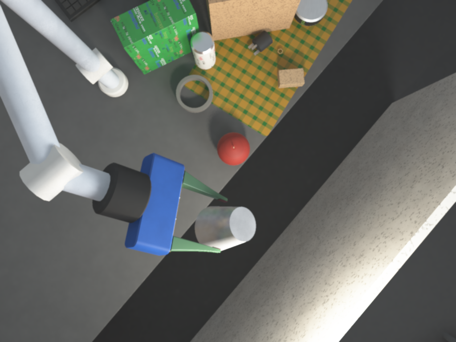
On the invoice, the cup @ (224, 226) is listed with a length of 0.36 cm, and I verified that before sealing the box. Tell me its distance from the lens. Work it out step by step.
0.36 cm can't be right, so I'll go by the picture.
Real size ≈ 10.3 cm
Opposite edges: (194, 228), (255, 229)
Size in the image = √((255 - 194)² + (229 - 228)²) = 61 px
Focal length ≈ 410 px
Depth = focal length × real size / size in the image = 410 × 10.3 / 61 = 69.2 cm
